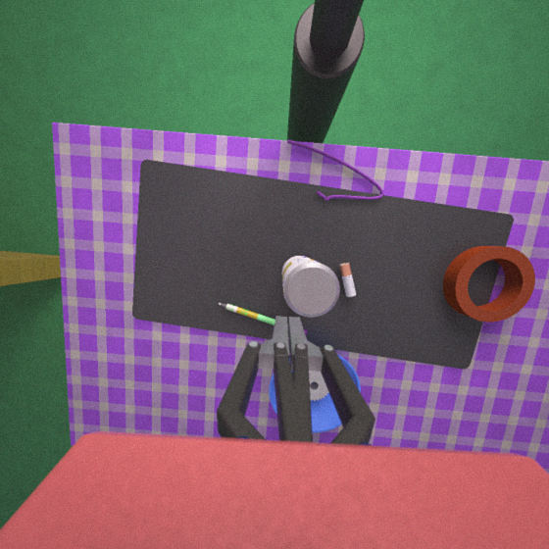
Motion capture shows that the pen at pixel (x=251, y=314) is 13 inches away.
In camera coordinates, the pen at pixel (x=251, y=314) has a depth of 13 inches.
